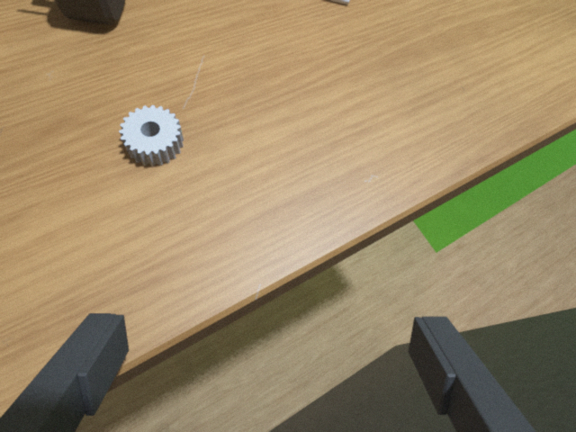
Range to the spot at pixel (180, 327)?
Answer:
0.135 m
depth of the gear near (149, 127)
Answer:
0.159 m
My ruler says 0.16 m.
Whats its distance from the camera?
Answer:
0.16 m
